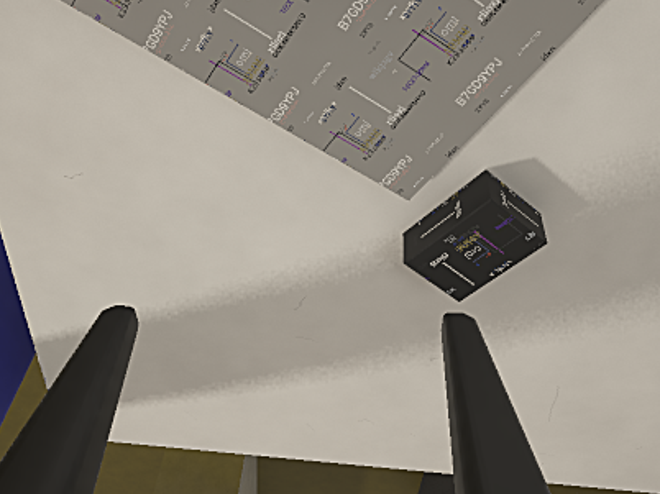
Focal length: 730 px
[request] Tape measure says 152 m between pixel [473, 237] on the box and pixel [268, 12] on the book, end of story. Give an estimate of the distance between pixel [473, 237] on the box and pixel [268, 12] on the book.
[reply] Roughly 152 millimetres. The 152 m figure must have the wrong number or unit.
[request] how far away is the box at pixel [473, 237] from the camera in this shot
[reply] About 370 millimetres from the camera.
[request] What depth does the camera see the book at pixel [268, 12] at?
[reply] The camera is 305 millimetres from the book at pixel [268, 12].
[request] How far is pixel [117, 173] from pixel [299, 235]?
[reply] The distance is about 104 millimetres.
